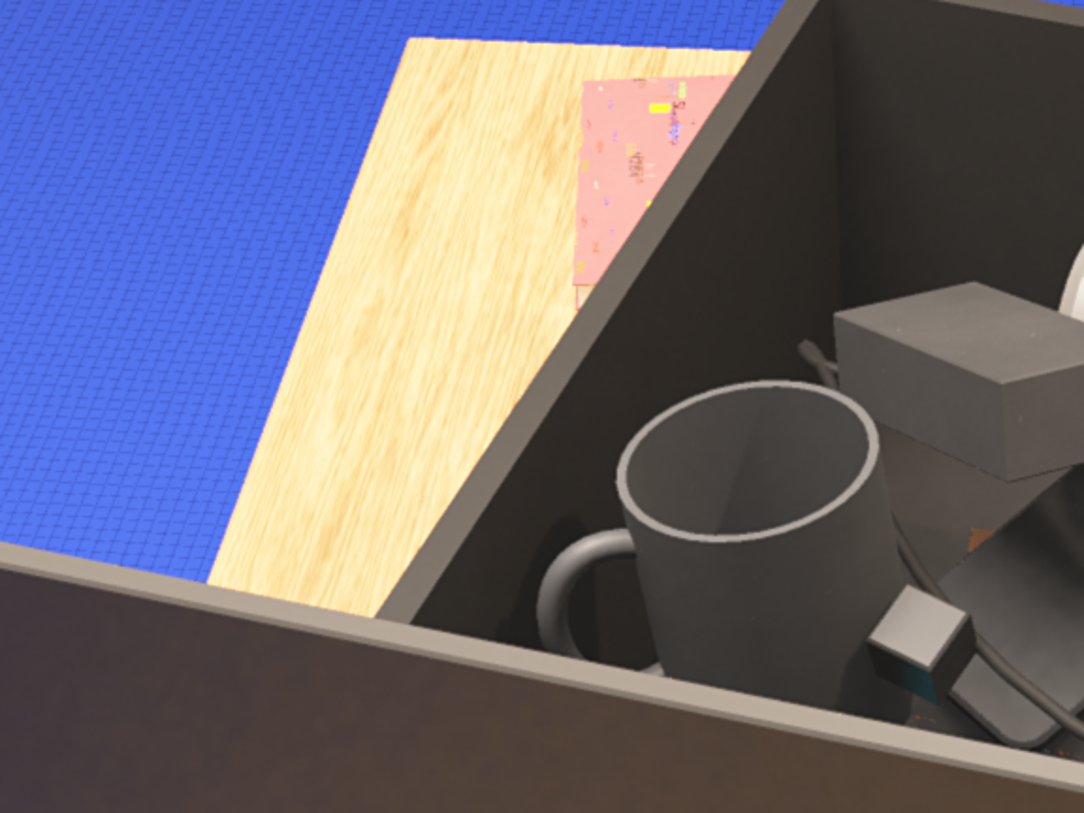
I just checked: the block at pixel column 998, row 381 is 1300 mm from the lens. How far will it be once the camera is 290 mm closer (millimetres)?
1010 mm.
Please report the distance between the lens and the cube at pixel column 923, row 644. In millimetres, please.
1261 mm.
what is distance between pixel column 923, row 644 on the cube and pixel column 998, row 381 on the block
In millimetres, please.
120 mm.
